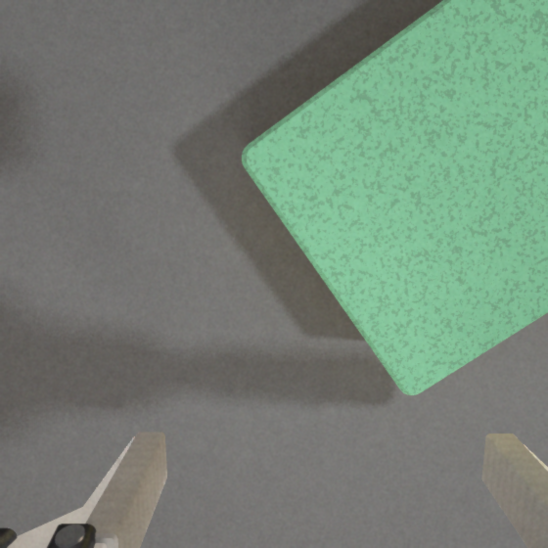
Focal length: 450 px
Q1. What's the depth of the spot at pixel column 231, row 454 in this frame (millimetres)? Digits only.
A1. 146

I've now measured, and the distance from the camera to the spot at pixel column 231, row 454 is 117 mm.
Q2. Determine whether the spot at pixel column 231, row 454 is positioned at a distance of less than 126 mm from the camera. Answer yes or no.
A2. Yes

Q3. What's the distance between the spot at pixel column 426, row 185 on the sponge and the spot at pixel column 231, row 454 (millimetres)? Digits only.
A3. 83

